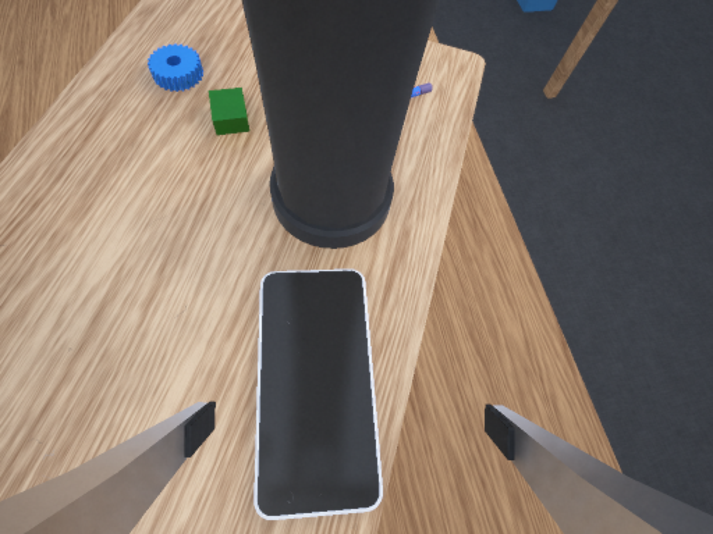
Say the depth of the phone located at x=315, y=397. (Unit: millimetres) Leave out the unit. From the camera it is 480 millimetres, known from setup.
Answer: 480
